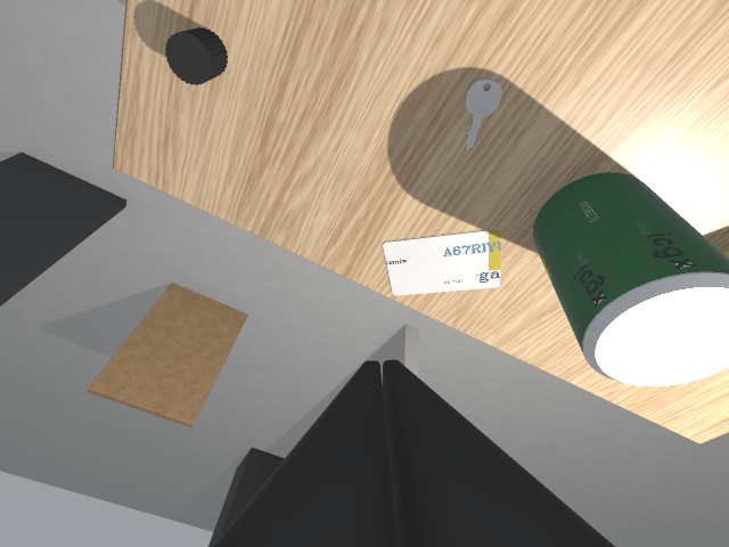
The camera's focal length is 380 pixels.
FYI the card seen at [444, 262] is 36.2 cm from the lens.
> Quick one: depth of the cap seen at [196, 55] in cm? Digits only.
24.9
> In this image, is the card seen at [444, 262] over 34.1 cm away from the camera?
Yep
